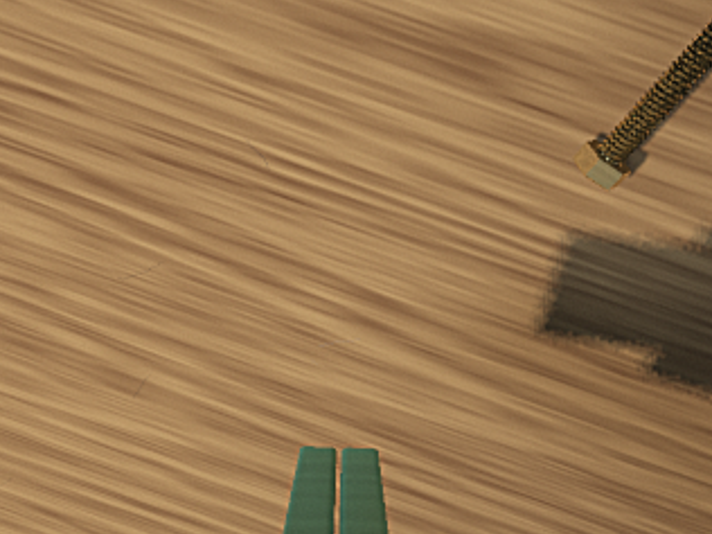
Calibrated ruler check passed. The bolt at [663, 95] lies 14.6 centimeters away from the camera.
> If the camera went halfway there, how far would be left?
7.3 centimeters
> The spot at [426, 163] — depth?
16.9 centimeters
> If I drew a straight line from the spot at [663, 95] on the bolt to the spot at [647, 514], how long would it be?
11.5 centimeters
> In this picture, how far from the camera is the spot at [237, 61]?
16.5 centimeters
